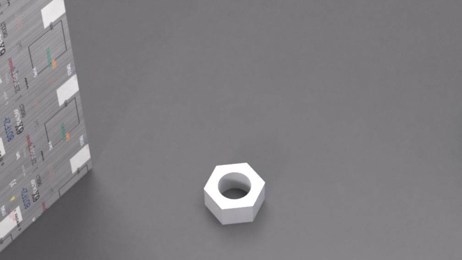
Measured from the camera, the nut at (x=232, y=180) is 92 cm away.
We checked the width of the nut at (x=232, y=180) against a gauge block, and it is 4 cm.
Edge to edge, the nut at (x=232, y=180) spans 4 cm.
